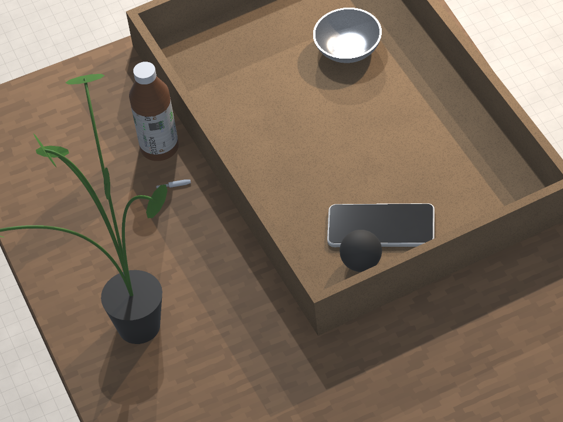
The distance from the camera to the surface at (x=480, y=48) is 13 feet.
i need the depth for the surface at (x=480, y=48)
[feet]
13 feet
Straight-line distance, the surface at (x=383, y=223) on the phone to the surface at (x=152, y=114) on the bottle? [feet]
1 foot
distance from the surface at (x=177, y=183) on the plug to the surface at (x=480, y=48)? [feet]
4 feet
